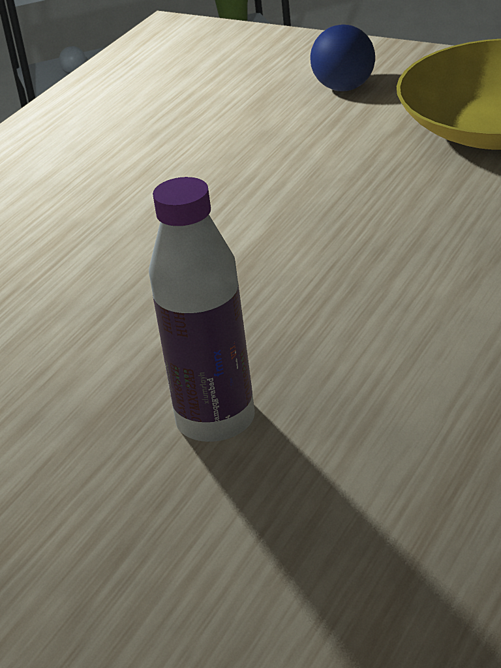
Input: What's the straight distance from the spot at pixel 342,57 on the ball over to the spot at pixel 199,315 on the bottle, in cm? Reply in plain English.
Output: A string stretched from the spot at pixel 342,57 on the ball to the spot at pixel 199,315 on the bottle would measure 45.3cm.
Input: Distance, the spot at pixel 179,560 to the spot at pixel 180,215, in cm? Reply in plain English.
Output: The Euclidean distance from the spot at pixel 179,560 to the spot at pixel 180,215 measures 18.4cm.
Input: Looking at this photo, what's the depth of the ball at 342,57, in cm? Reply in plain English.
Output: The camera is separated from the ball at 342,57 by 107.9cm.
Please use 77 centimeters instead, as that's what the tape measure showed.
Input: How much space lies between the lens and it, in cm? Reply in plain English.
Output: The ball at 342,57 has a depth from the camera of 77cm.
